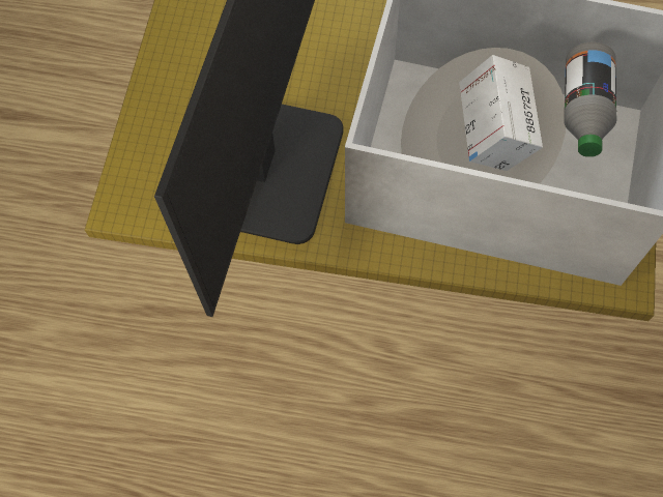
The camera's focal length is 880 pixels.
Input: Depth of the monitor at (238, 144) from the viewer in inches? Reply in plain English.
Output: The depth of the monitor at (238, 144) is 41.3 inches.
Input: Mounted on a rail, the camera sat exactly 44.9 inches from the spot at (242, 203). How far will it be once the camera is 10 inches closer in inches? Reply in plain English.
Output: It works out to 34.9 inches.
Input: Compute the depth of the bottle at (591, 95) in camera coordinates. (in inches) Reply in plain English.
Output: The distance from the camera to the bottle at (591, 95) is 44.5 inches.
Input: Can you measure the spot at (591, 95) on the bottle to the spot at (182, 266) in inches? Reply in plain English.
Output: The 3D distance between the spot at (591, 95) on the bottle and the spot at (182, 266) comes to 44.5 inches.
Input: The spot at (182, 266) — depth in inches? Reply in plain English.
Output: The camera sees the spot at (182, 266) at a depth of 79.1 inches.
